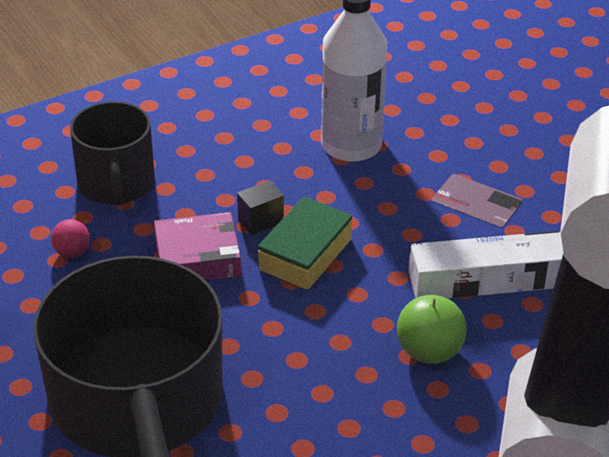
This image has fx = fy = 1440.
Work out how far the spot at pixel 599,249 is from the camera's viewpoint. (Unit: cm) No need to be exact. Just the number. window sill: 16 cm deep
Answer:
97
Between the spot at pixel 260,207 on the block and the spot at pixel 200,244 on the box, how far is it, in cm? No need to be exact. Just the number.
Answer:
8
